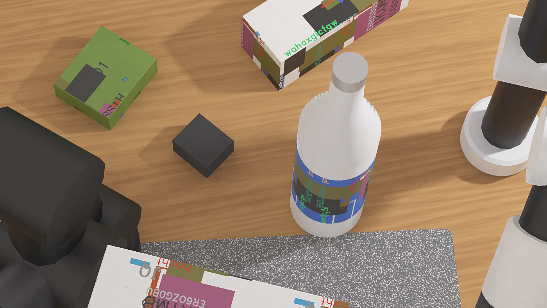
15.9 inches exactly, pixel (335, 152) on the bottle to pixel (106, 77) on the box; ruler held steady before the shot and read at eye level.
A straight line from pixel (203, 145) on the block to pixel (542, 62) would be 17.9 inches long.
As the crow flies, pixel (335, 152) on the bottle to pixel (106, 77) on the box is 15.9 inches.
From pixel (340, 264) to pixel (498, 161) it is 9.6 inches.
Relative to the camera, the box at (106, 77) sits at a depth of 67.9 inches.
